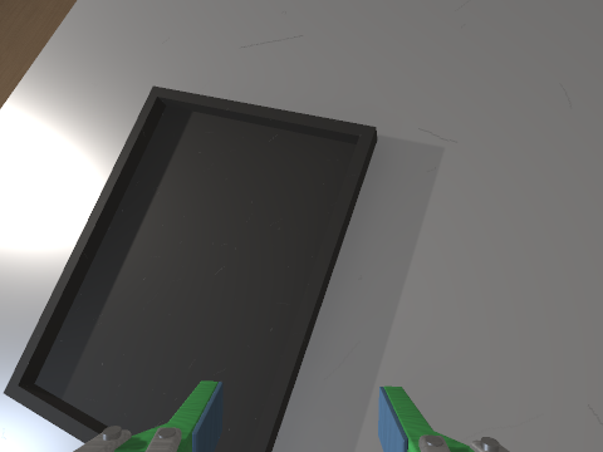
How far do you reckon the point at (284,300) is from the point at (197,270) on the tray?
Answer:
About 5 cm
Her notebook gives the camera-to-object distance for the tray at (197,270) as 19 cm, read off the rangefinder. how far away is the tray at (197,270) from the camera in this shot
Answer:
19 cm
